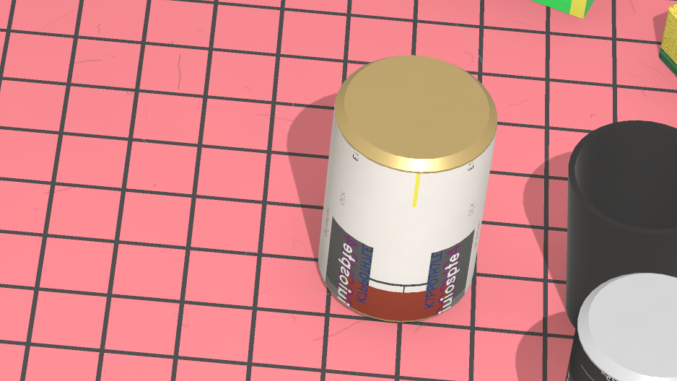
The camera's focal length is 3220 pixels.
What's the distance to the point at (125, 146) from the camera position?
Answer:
1.57 metres
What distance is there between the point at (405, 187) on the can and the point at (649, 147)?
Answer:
0.13 metres
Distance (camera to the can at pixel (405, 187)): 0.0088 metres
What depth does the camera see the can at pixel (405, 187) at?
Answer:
0.0088 metres can't be right. It looks like about 1.44 metres.
